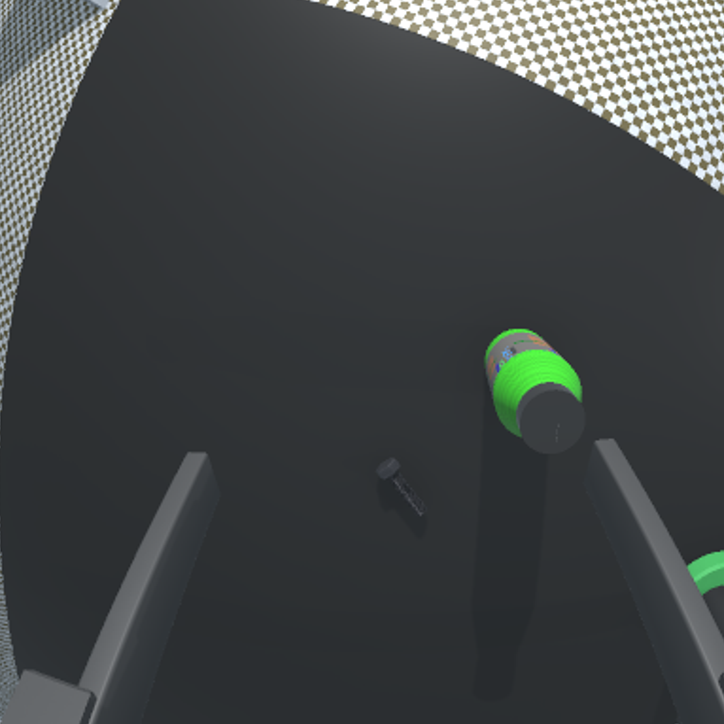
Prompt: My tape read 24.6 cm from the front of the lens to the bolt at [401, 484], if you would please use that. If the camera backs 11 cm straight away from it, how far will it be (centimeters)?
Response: 35.6 cm

